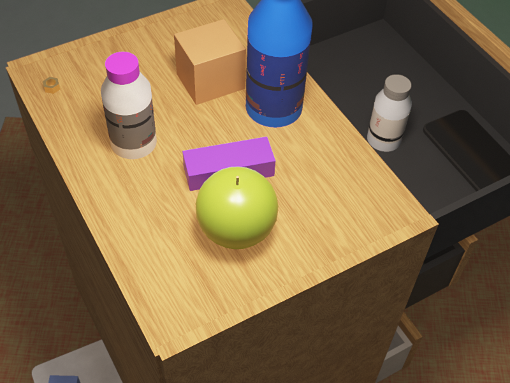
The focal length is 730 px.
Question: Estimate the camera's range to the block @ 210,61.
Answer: around 74.9 cm

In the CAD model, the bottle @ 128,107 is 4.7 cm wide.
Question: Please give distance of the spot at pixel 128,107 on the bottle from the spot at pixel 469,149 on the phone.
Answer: around 45.7 cm

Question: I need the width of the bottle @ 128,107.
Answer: 4.7 cm

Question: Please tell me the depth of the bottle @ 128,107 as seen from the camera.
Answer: around 70.6 cm

